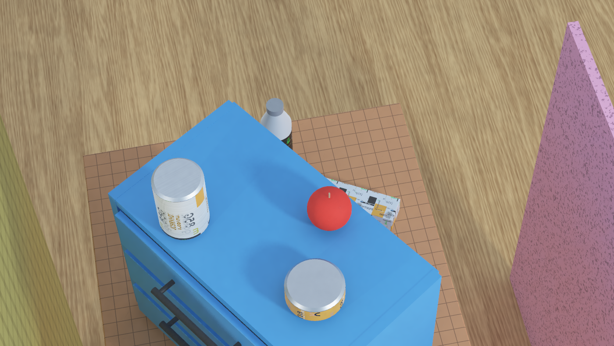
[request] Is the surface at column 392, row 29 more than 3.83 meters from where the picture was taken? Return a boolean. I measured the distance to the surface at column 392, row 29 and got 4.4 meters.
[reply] True.
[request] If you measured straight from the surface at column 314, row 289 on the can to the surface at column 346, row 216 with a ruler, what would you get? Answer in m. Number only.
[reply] 0.15
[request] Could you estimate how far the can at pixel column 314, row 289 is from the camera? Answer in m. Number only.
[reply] 2.21
